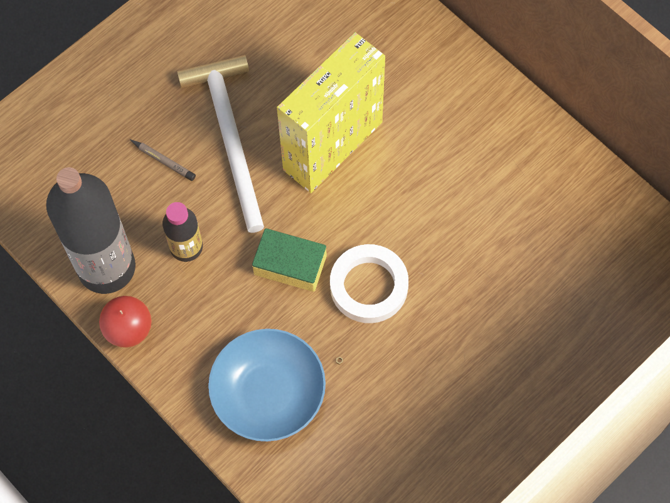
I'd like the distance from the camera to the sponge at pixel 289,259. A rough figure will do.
2.1 meters.
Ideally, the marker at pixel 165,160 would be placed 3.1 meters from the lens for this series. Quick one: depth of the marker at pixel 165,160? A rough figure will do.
2.2 meters.
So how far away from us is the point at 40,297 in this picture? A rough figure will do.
3 meters.
